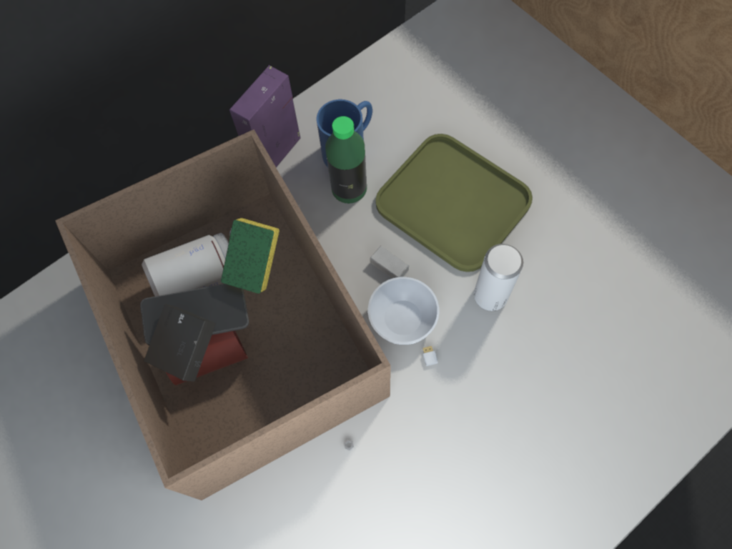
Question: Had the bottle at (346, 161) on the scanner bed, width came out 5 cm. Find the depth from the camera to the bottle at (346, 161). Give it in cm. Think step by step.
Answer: Actual size ~ 5.0 cm (as stated)
Edges: (327, 161), (365, 158)
Apparent size = sqrt((365 - 327)**2 + (161 - 158)**2) = 38 px
Focal length ~ 680 px
Distance = focal length * actual size / apparent size = 680 * 5.0 / 38 = 89.5 cm
